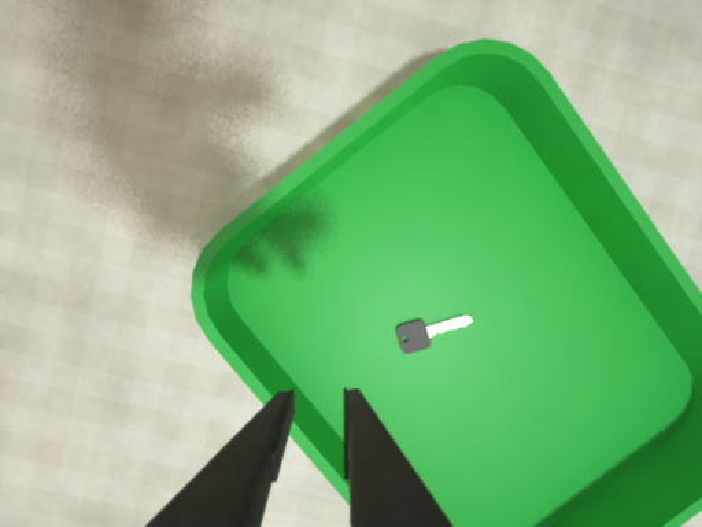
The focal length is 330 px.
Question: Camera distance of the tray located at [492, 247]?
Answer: Somewhere near 22.7 centimeters.

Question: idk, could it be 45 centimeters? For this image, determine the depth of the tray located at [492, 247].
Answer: 22.7 centimeters, roughly.

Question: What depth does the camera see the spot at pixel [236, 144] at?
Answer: Around 22 centimeters.

